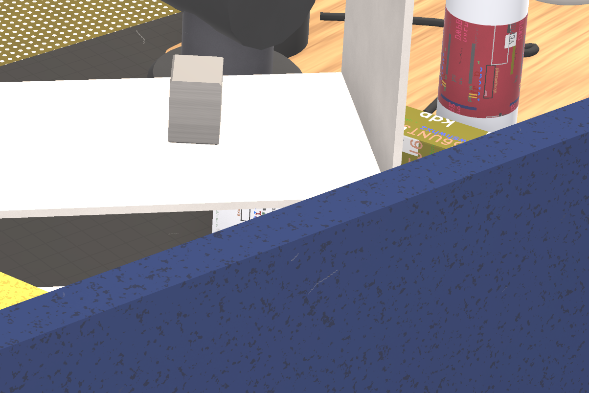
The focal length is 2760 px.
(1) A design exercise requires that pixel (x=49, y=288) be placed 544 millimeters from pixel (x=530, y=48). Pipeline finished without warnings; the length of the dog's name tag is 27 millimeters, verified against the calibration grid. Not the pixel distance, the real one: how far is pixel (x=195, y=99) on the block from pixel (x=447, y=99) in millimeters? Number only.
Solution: 374
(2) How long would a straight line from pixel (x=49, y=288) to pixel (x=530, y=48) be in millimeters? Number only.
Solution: 528
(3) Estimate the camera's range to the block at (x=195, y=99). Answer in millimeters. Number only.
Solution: 1692
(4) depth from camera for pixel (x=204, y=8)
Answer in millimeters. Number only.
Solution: 1995
